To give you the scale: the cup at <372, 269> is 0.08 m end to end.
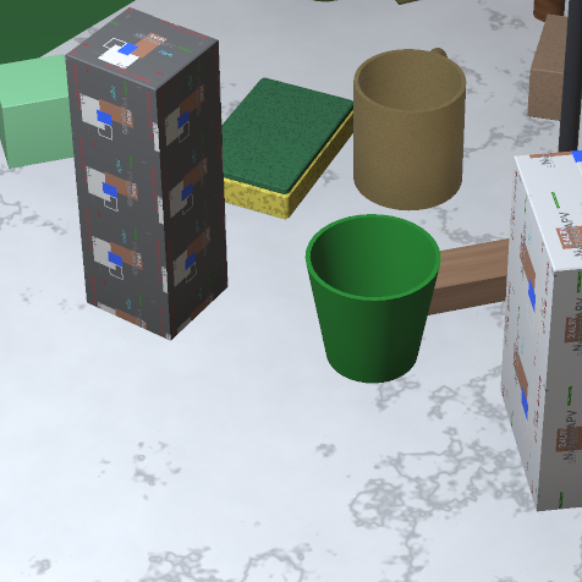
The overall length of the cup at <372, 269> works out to 0.08 m.
